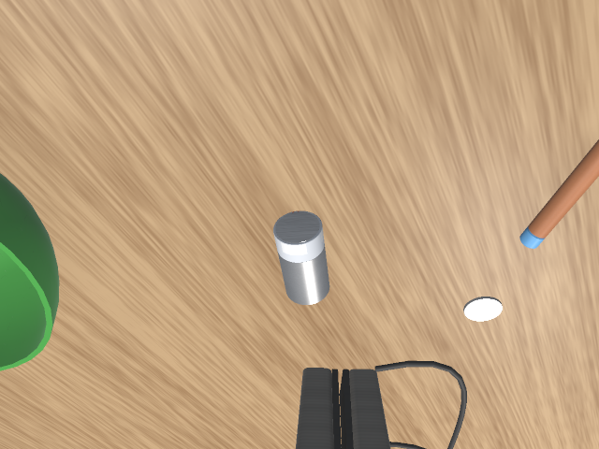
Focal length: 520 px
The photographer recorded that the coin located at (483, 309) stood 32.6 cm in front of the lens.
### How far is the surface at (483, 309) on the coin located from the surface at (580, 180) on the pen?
11.1 cm

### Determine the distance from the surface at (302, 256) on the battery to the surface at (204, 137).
7.6 cm

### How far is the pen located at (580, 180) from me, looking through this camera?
24.5 cm

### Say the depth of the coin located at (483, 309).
32.6 cm

